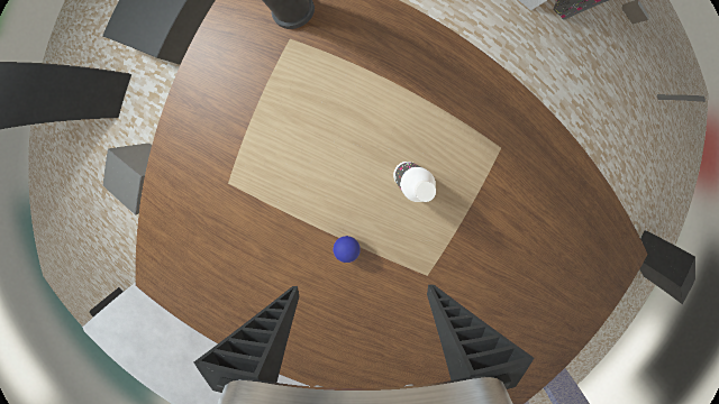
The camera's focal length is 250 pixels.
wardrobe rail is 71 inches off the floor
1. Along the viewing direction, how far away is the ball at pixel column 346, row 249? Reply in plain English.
Relative to the camera, the ball at pixel column 346, row 249 sits at a depth of 19.4 inches.
